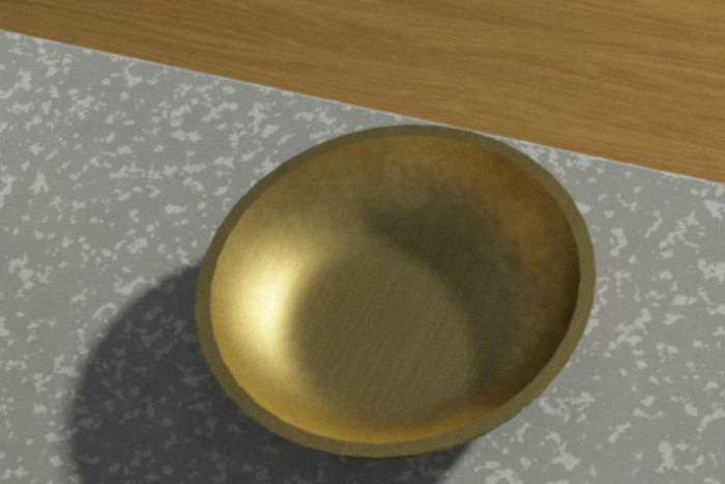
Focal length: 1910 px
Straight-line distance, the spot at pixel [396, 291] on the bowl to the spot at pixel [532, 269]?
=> 2.8 centimeters
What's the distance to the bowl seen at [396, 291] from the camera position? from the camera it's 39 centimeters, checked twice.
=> 39 centimeters
